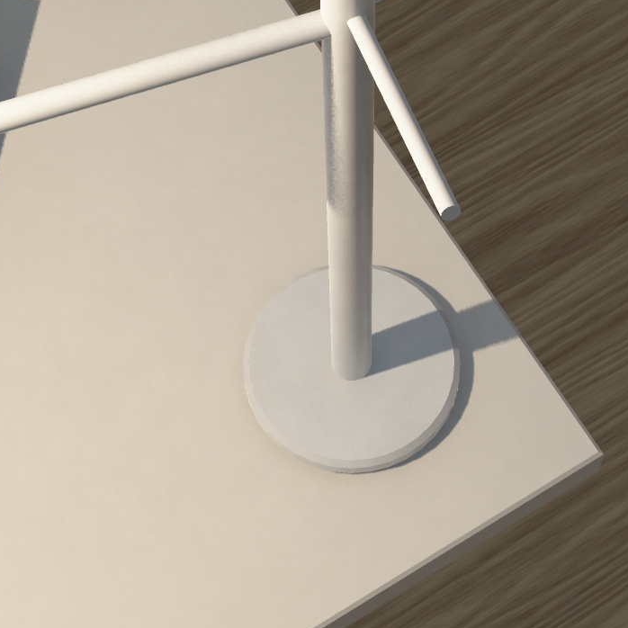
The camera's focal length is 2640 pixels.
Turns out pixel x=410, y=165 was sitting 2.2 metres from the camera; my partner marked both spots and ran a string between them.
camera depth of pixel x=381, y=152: 1.3 metres
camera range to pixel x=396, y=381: 1.2 metres
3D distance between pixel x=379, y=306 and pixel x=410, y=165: 1 metre
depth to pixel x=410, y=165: 2.2 metres
